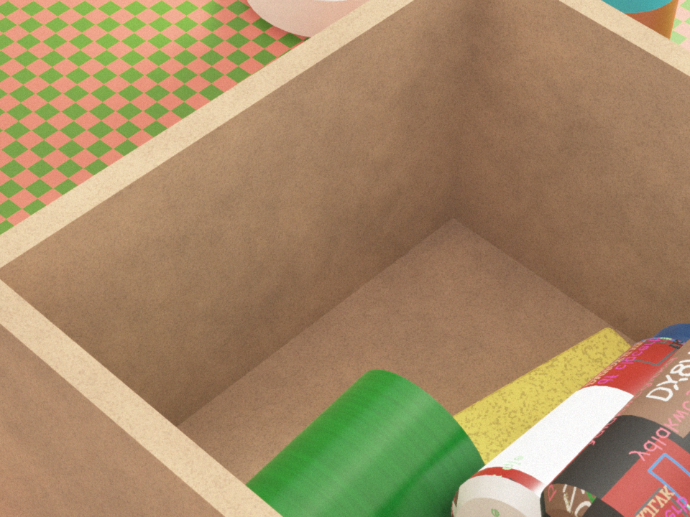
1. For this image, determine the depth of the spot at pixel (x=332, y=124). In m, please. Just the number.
0.741
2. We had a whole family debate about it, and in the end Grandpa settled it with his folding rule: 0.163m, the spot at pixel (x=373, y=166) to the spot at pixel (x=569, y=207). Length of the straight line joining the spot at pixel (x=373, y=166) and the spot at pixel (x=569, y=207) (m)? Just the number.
0.163
